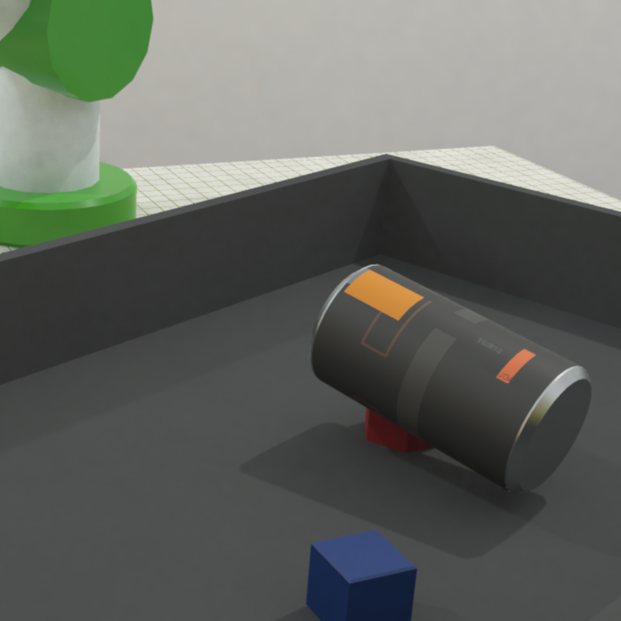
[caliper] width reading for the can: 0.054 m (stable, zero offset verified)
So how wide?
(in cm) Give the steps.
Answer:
Physical size ≈ 5.4 cm (given)
There's nothing to calculate: the width is 5.4 cm.
